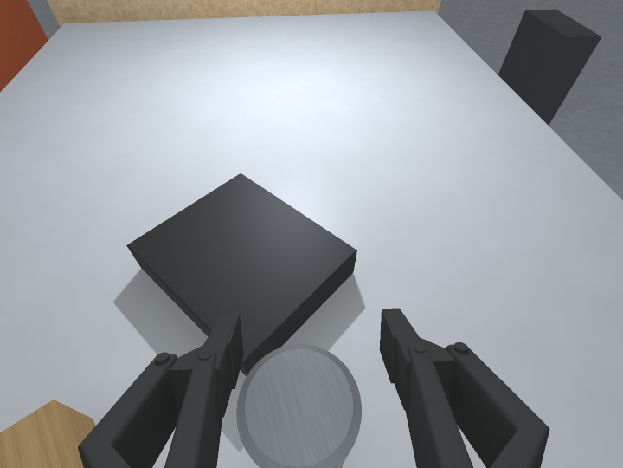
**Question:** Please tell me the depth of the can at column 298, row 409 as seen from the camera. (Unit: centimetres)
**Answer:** about 14.2cm

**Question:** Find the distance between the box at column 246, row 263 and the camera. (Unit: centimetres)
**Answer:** about 30.5cm

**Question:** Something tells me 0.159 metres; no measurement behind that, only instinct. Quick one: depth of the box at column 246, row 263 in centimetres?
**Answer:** about 30.5cm

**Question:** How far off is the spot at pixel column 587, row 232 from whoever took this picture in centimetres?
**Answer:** about 38.2cm

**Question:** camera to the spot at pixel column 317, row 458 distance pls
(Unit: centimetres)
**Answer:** about 13.1cm

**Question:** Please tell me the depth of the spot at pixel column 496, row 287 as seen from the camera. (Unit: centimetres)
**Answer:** about 33.5cm

